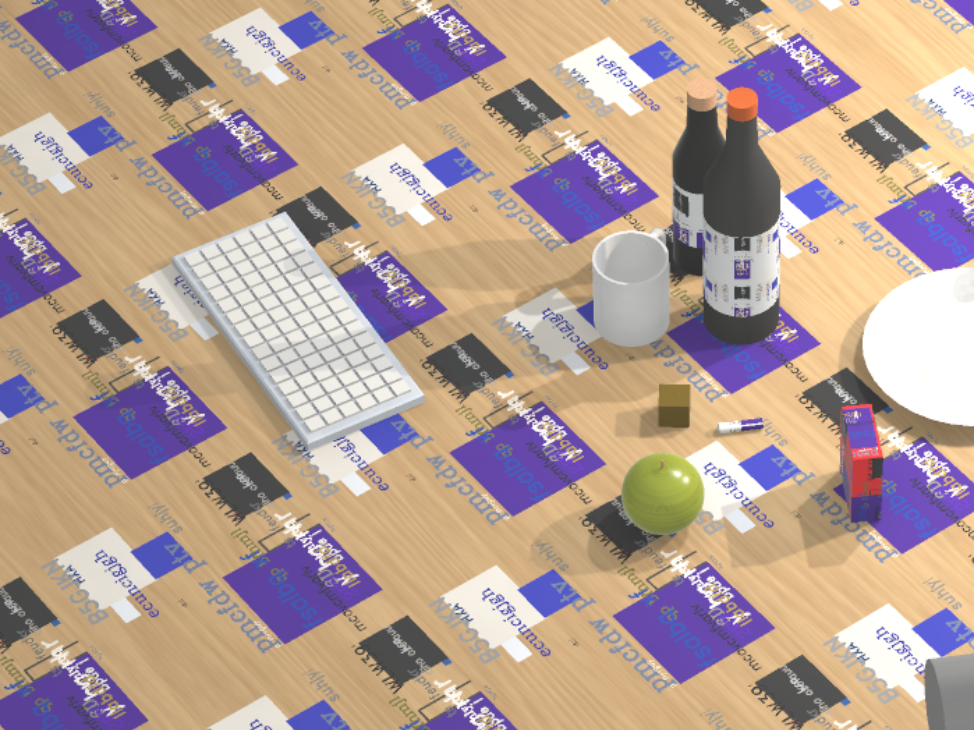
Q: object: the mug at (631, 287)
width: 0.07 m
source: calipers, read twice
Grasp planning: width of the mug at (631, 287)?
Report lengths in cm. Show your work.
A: Physical span ≈ 7.0 cm (as stated)
Answer: 7.0 cm
